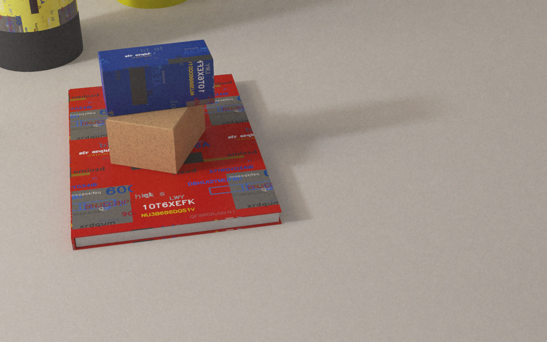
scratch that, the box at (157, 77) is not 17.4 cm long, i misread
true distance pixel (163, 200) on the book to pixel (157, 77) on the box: 8.9 cm
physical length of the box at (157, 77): 8.1 cm
